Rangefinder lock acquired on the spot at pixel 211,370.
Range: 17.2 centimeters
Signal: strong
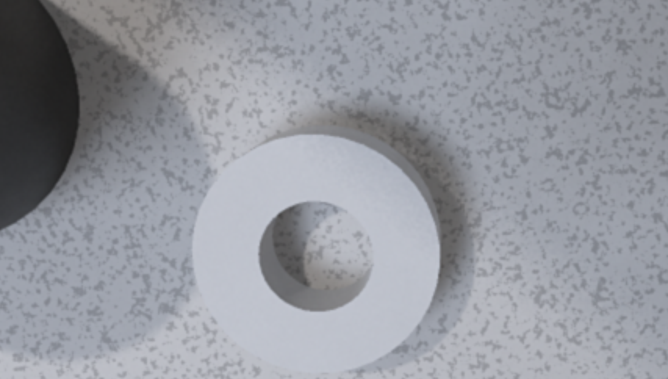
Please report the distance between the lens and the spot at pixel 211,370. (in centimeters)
17.2 centimeters
